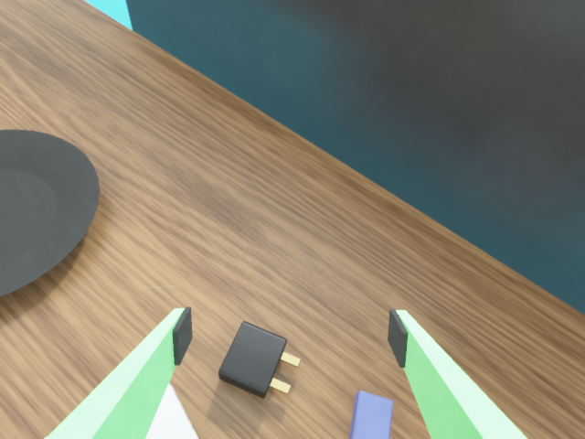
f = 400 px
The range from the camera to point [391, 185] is 64.2 cm.
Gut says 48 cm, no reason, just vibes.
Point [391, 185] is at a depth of 64.2 cm.
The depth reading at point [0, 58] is 51.7 cm.
